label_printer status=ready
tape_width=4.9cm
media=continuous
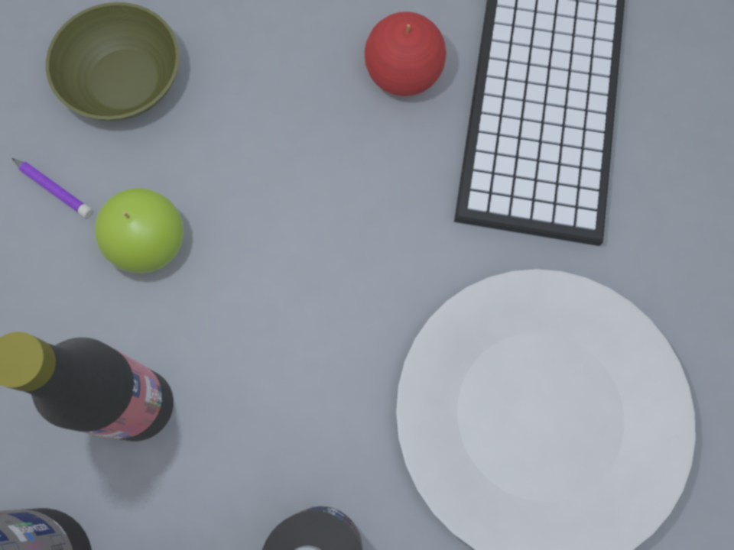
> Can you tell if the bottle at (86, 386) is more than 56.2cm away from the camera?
no
